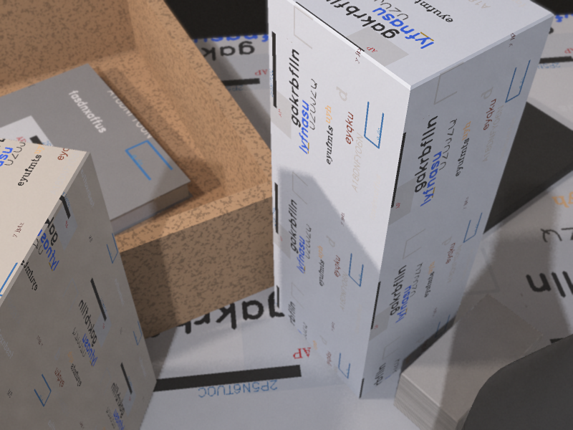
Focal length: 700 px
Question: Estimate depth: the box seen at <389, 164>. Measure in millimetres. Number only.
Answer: 233

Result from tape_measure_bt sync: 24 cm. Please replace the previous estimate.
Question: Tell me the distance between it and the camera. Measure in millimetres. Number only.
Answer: 240

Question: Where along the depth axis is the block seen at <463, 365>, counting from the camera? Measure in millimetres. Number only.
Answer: 339

